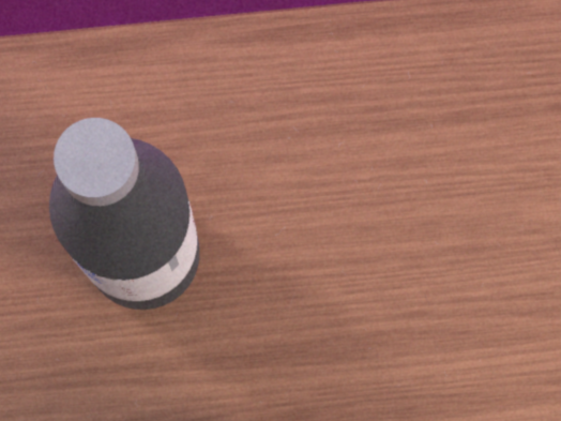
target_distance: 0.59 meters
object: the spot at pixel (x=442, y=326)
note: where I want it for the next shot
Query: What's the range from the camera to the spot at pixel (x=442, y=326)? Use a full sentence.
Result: The camera is separated from the spot at pixel (x=442, y=326) by 0.748 meters.
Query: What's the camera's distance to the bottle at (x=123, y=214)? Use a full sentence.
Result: The bottle at (x=123, y=214) is at a depth of 0.565 meters.
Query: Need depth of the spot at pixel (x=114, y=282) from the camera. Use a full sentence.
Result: The spot at pixel (x=114, y=282) is at a depth of 0.641 meters.
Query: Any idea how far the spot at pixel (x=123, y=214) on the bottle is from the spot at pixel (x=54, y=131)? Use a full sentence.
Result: Taking depth into account, the spot at pixel (x=123, y=214) on the bottle and the spot at pixel (x=54, y=131) are 0.212 meters apart.
